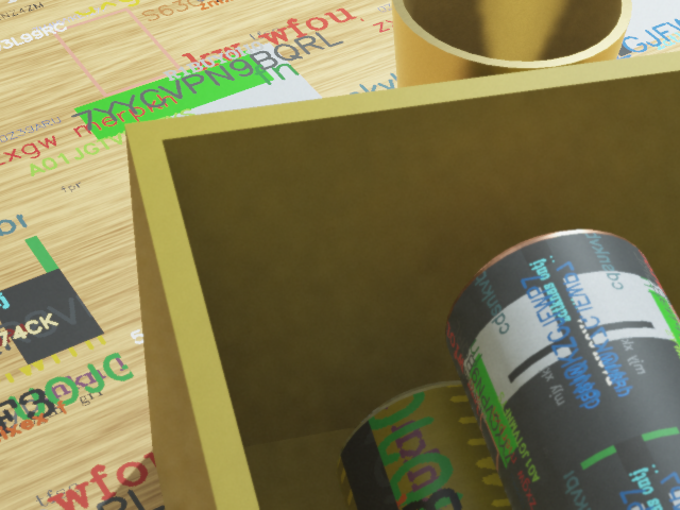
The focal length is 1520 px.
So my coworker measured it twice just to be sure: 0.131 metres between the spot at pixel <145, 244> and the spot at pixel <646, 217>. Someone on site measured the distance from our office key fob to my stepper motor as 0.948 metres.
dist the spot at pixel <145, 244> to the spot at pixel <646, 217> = 0.131 metres
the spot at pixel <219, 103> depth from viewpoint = 0.509 metres
